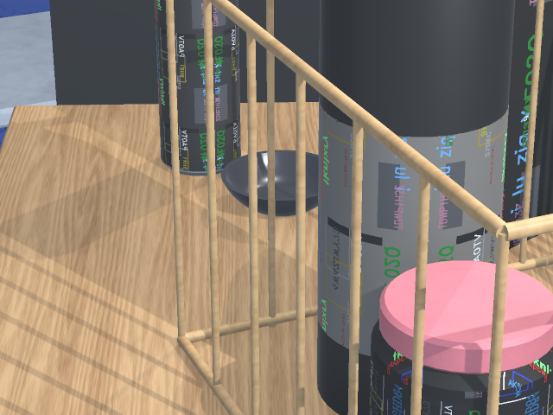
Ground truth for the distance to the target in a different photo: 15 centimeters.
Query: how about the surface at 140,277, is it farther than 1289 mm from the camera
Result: No
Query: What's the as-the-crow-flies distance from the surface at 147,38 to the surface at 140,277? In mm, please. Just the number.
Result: 589
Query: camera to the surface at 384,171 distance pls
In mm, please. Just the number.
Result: 706
